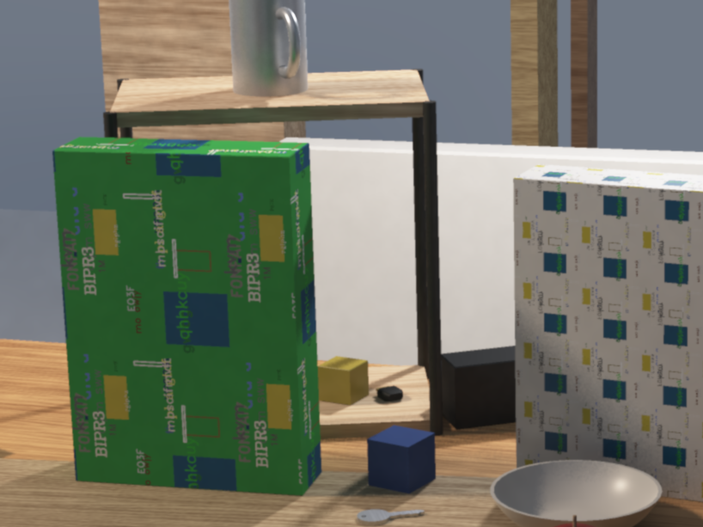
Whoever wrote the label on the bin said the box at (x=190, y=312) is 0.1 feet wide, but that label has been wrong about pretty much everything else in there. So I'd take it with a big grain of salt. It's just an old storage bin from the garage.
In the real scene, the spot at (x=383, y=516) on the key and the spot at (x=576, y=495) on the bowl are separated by 0.5 feet, point to point.
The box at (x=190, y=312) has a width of 0.7 feet.
